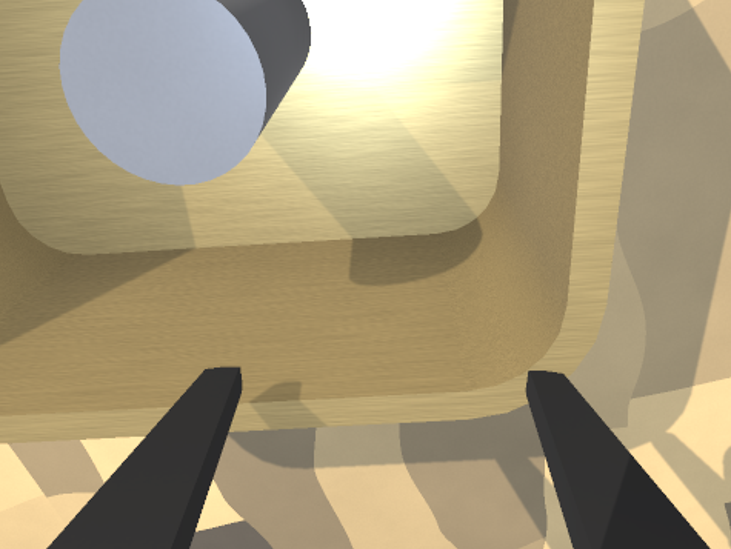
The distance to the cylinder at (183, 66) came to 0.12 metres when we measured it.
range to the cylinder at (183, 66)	0.12 metres.
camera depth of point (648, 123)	0.21 metres.
